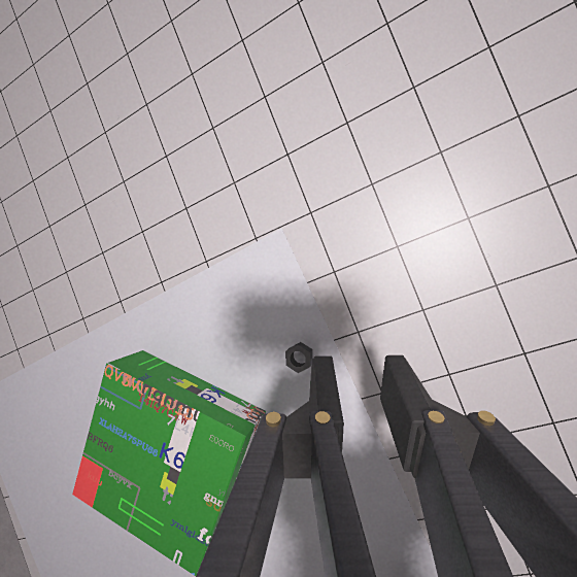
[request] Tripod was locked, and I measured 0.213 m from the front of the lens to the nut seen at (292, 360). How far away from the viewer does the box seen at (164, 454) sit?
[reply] ~0.208 m
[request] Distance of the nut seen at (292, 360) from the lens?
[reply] 0.213 m
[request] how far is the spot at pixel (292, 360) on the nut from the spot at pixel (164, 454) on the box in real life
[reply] ~0.1 m
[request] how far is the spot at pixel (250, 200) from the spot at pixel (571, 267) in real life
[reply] ~0.185 m
